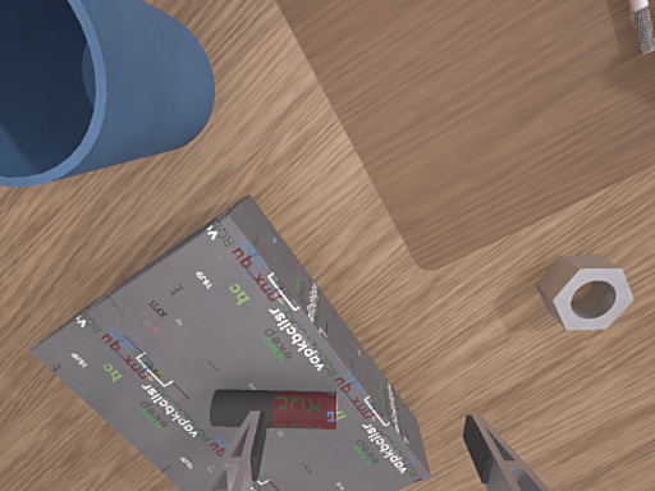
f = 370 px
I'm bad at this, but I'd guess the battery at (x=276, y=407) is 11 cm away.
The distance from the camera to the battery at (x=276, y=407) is 19.1 cm.
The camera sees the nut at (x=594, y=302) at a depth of 22.2 cm.
